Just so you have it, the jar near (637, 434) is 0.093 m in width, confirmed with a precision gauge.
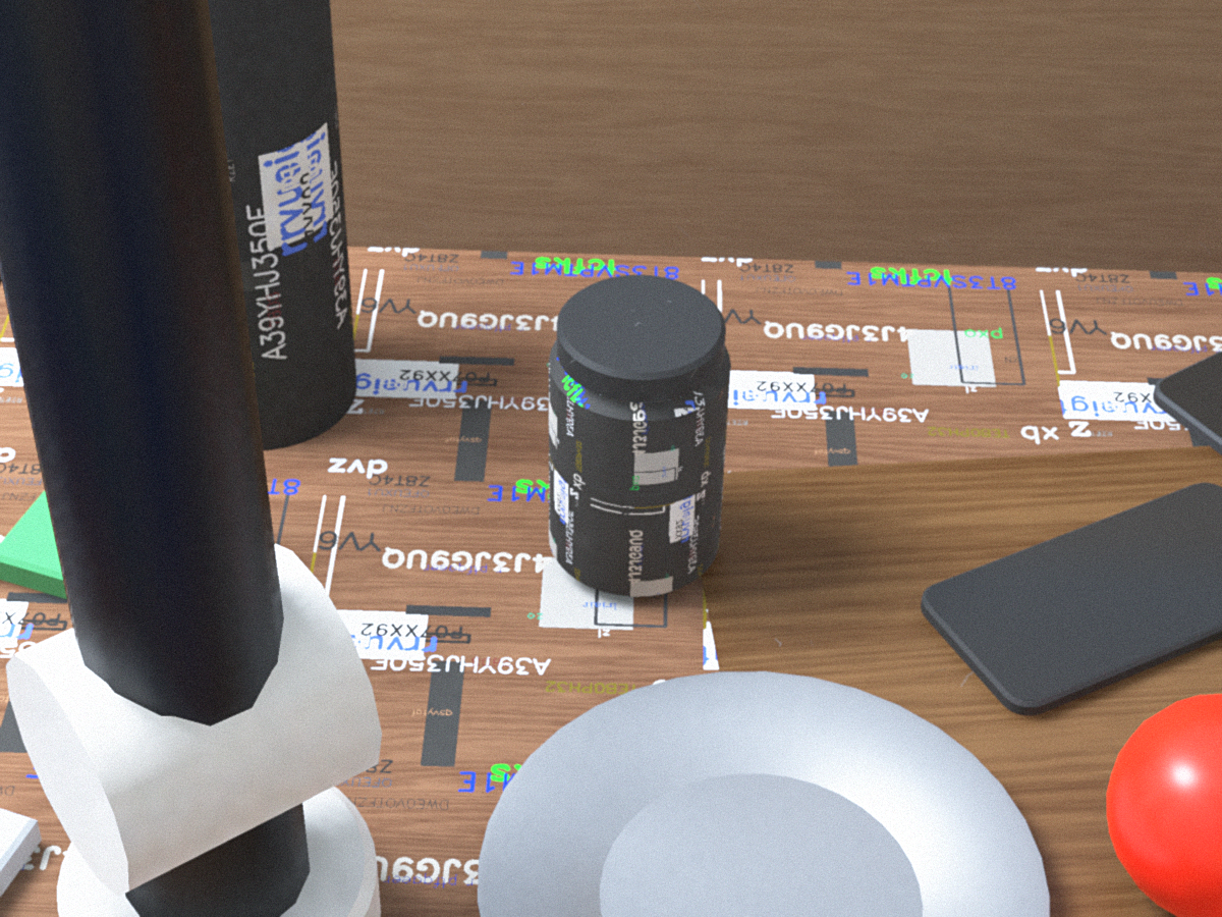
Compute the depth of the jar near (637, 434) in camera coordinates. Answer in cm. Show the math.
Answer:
Physical span = 9.3 cm (given)
Edges: (549, 436), (725, 436)
Span in pixels = 725 - 549 = 176 px
Focal length ≈ 2300 px
Distance from the camera = focal length * physical span / span in pixels = 2300 * 9.3 / 176 = 121.5 cm
